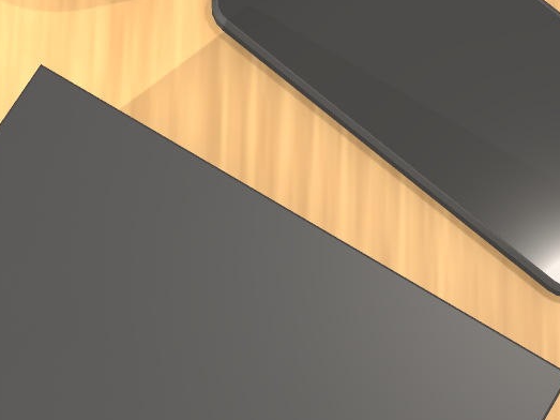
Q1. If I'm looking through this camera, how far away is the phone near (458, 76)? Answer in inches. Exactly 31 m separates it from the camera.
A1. About 31.4 inches, going by the photo. Is 31 m a typo?

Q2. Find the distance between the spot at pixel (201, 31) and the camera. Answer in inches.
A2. 31.8 inches

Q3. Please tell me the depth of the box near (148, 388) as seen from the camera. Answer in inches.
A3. 27 inches

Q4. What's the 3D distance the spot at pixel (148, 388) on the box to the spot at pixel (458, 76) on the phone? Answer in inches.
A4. 6.9 inches

